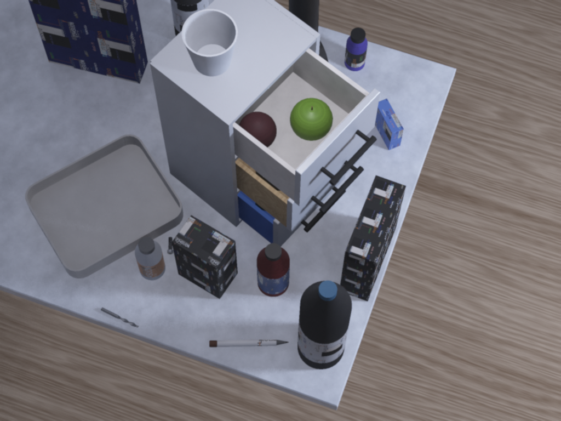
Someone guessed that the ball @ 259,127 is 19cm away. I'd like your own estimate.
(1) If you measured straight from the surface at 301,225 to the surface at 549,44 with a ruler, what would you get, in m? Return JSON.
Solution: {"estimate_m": 1.23}
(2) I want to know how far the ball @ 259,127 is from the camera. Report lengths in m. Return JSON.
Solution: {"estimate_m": 1.99}
